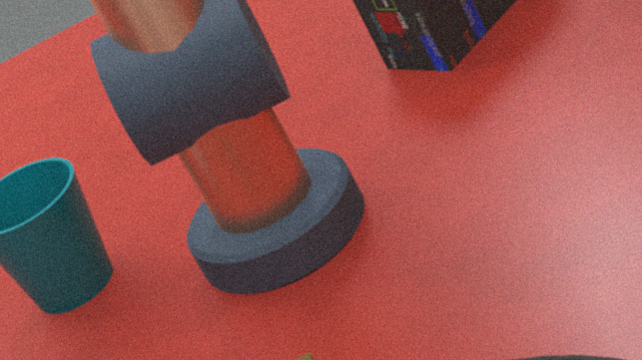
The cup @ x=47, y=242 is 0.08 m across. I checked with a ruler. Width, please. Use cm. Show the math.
True size ~ 8.0 cm (from the question)
Answer: 8.0 cm
